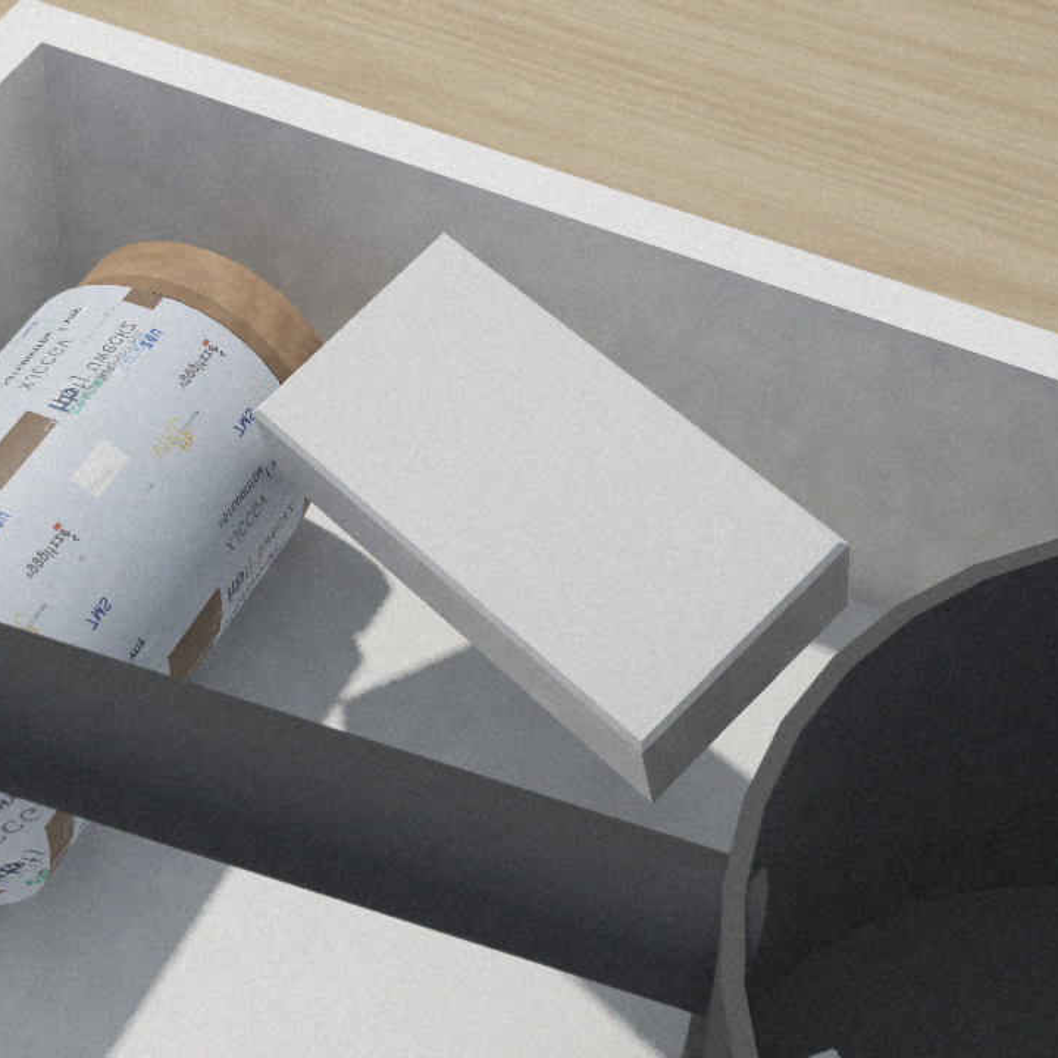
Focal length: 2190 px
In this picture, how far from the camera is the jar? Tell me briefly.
Looks like 37 cm.
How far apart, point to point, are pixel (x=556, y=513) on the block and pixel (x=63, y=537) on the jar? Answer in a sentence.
The distance is about 8.3 cm.
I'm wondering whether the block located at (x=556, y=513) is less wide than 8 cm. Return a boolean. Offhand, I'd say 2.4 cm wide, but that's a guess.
True
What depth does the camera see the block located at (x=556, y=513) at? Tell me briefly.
Around 36.2 cm.
